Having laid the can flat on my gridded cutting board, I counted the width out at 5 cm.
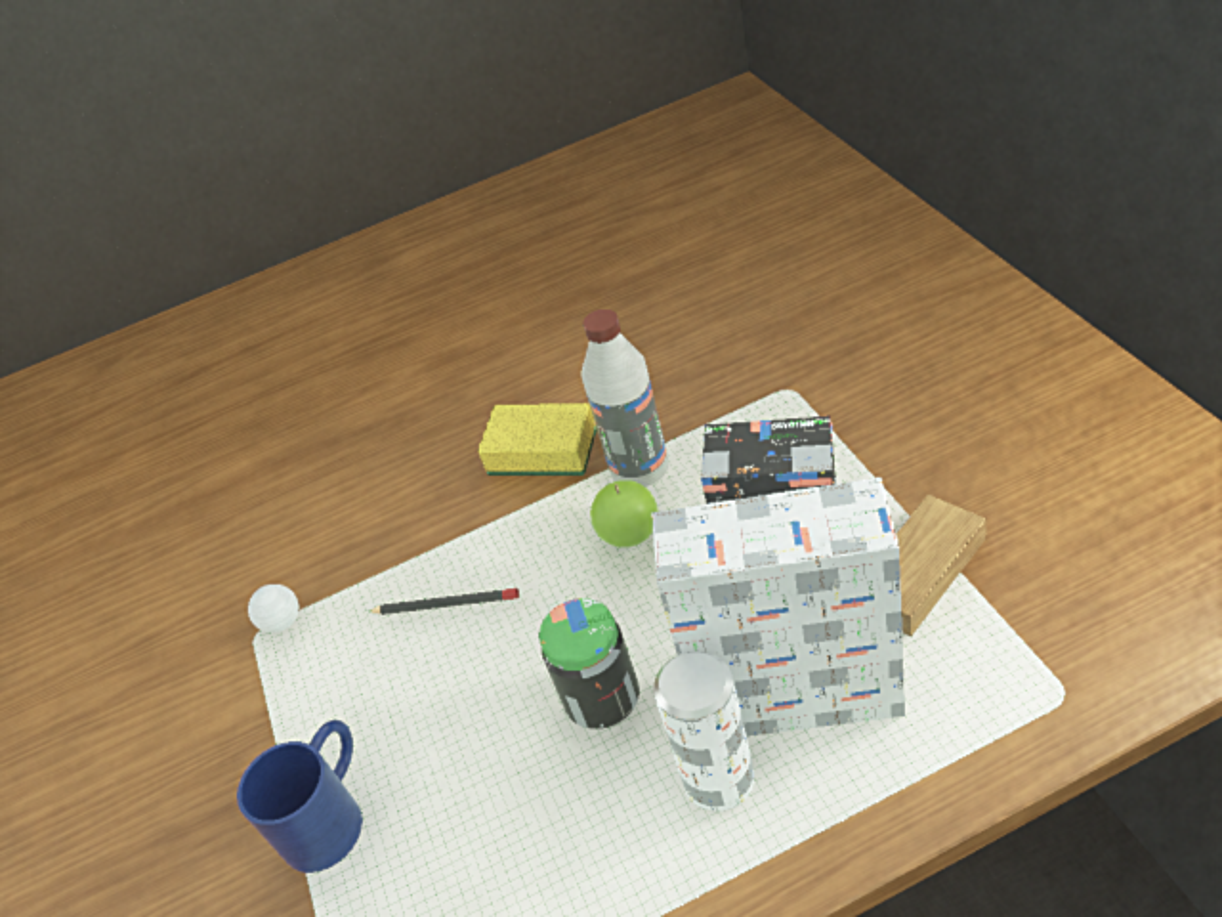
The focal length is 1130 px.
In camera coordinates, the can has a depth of 73.9 cm.
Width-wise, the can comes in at 5 cm.
